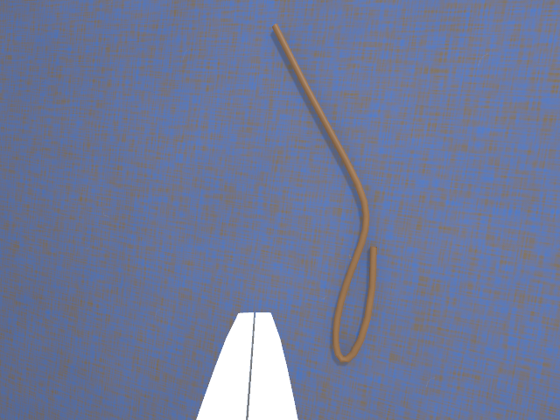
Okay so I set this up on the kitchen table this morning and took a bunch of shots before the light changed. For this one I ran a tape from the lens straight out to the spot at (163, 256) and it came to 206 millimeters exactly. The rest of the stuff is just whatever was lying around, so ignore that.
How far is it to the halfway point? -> Going by the figure you gave, it's 103 millimeters.
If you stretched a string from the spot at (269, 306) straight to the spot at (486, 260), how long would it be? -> 113 millimeters
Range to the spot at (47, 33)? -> It's 225 millimeters away.
